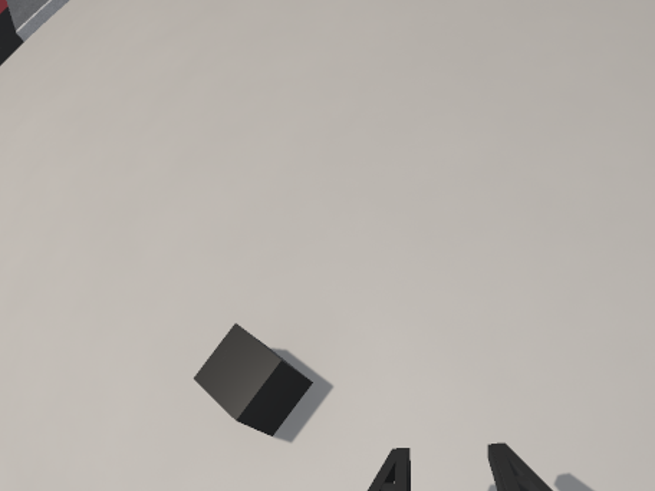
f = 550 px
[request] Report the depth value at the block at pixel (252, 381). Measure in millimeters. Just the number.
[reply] 208
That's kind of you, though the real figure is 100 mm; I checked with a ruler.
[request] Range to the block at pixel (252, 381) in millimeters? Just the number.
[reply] 100
